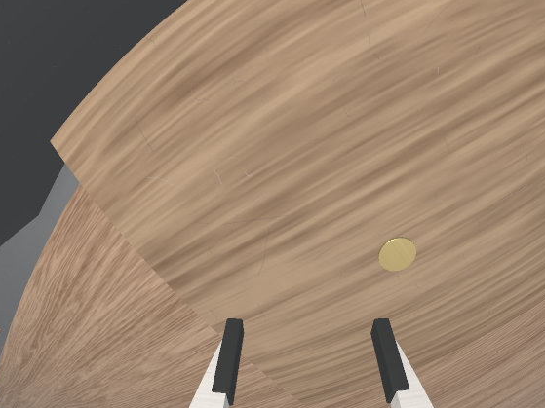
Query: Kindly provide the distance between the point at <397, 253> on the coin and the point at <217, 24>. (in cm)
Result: 16.4
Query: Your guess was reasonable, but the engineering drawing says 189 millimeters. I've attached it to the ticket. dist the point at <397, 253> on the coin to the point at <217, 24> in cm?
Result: 18.9
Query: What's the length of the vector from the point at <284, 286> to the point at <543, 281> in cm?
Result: 25.1
